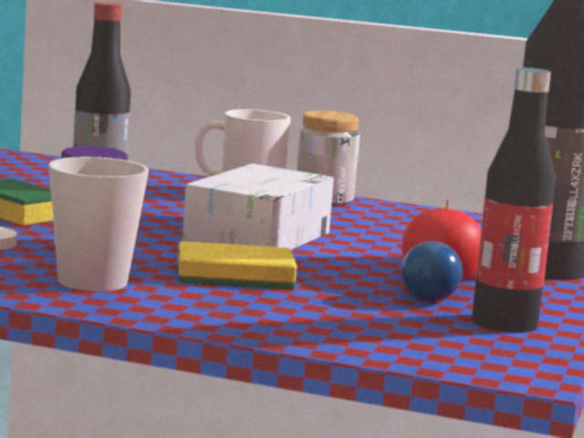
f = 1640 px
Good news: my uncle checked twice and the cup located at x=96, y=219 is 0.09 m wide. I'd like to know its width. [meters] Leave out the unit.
0.09

